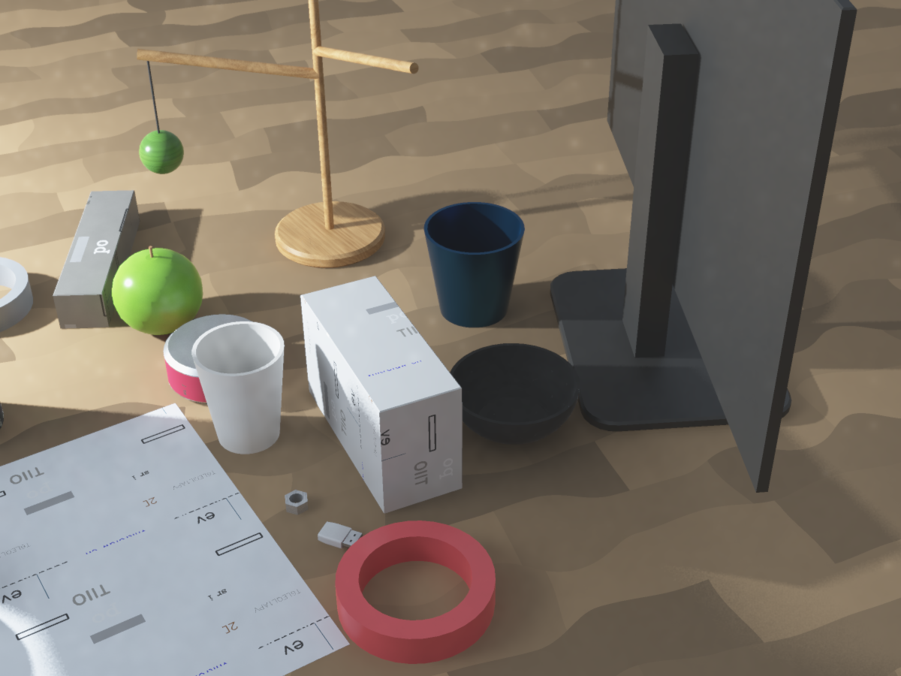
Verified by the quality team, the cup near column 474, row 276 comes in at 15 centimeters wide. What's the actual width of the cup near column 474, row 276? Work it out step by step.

True span: about 15.0 cm (as stated)
There's nothing to calculate: the width is 15.0 cm.
